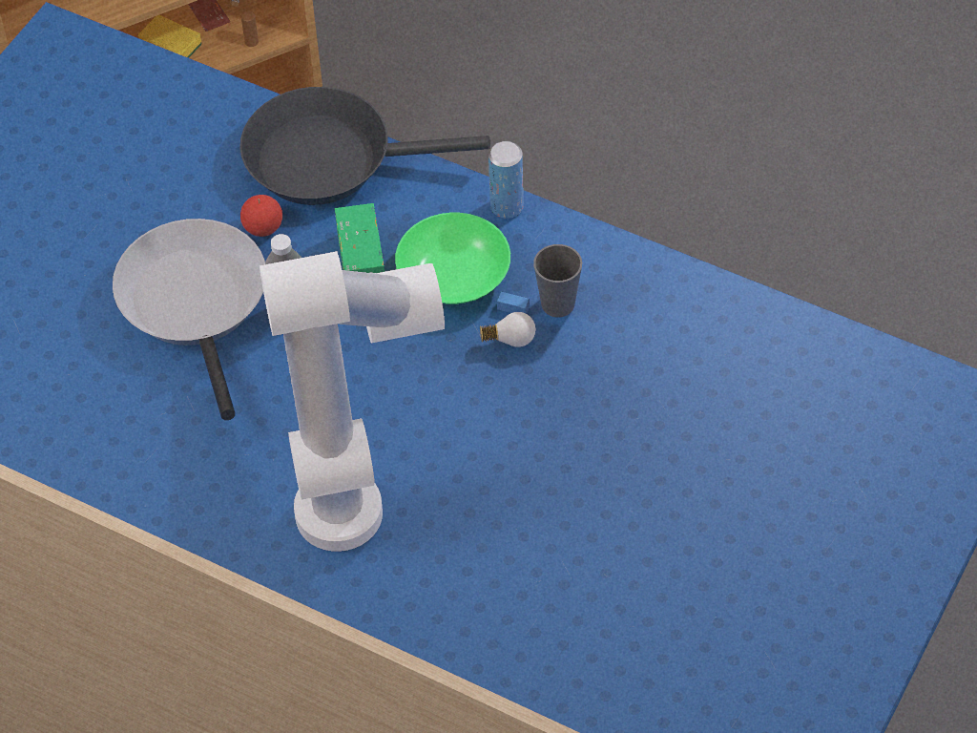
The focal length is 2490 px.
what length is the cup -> I make the cup about 0.11 meters.
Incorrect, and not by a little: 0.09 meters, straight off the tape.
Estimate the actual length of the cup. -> 0.09 meters end to end.
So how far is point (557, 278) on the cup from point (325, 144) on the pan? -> It comes to 0.39 meters.
